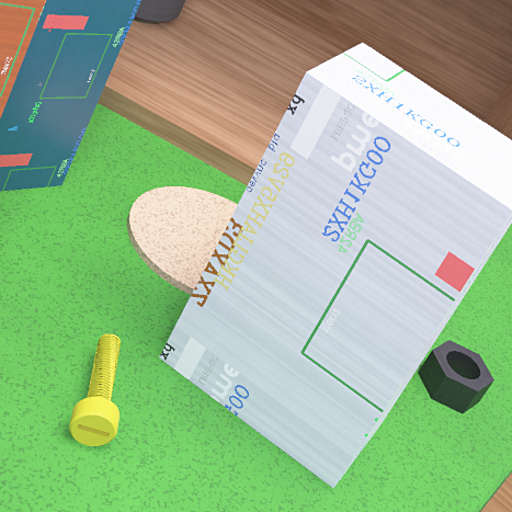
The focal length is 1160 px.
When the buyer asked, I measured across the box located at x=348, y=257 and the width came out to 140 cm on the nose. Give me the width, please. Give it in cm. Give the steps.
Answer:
140 cm can't be right, so I'll go by the picture.
Depth ≈ 48.3 cm
Opposite edges: (242, 197), (443, 327)
Apparent size = √((443 − 242)² + (327 − 197)²) = 239 px
True size = depth × apparent size ÷ focal length = 48.3 × 239 ÷ 1160 = 10.0 cm
